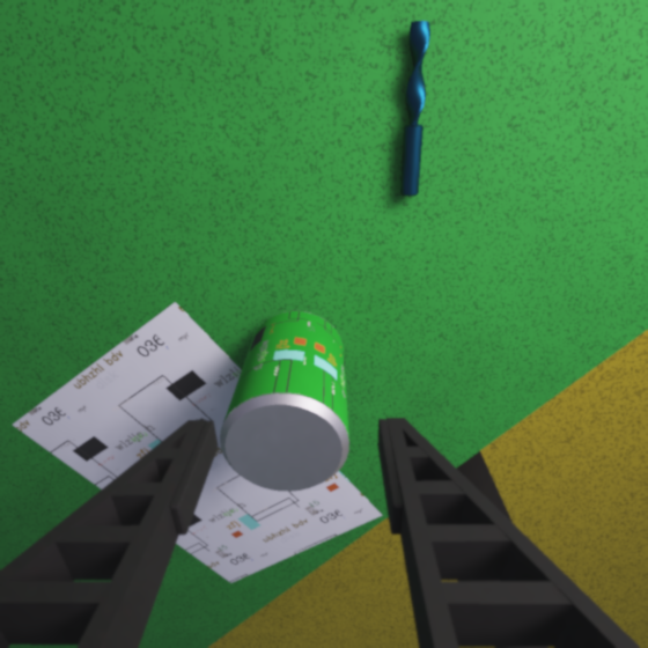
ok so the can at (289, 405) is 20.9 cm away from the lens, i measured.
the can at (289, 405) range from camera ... 20.9 cm
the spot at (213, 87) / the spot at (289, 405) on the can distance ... 19.3 cm
